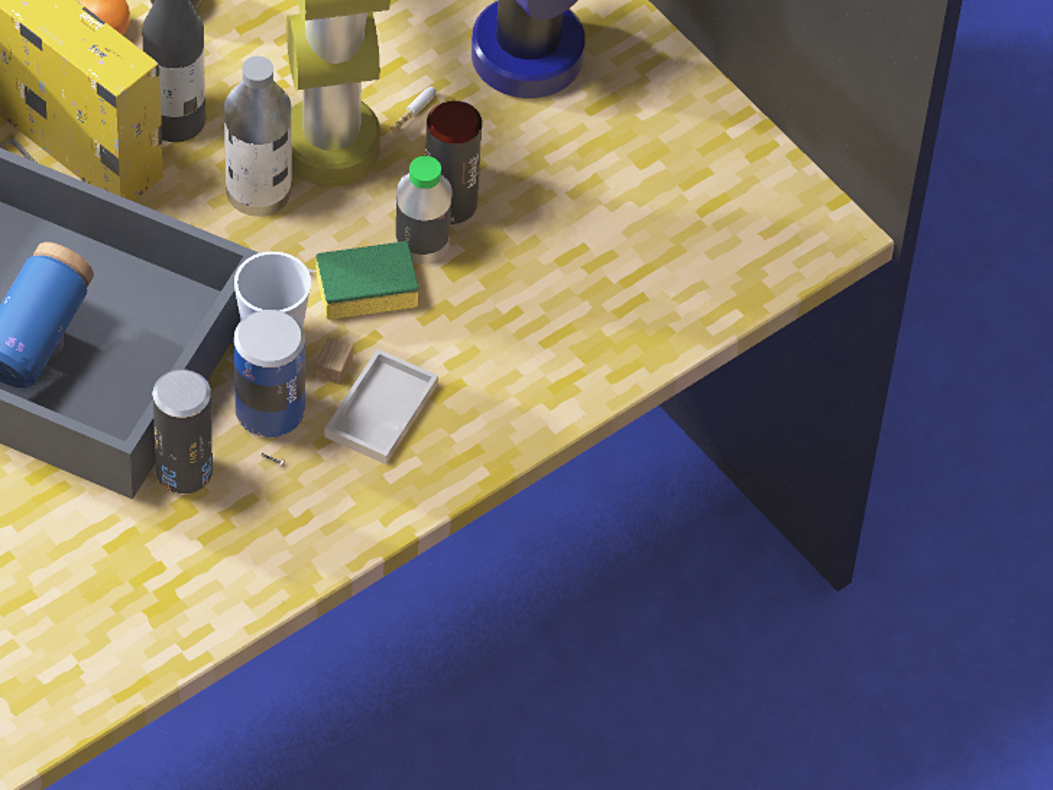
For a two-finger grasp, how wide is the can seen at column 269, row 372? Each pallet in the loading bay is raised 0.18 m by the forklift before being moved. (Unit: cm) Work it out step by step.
Distance ≈ 417.9 cm
Edges: (235, 373), (304, 373)
Apparent size = 304 - 235 = 69 px
Focal length ≈ 4510 px
True size = distance * apparent size / focal length = 417.9 * 69 / 4510 = 6.4 cm
